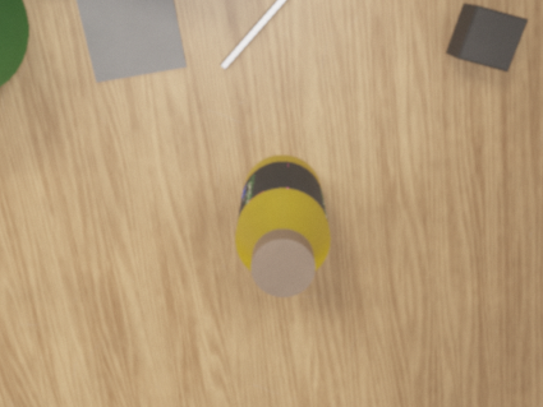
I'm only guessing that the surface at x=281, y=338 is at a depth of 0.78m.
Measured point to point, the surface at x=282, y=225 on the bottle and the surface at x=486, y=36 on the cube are 0.151m apart.
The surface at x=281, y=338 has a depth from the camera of 0.447m.
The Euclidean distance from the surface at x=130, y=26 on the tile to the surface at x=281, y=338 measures 0.226m.
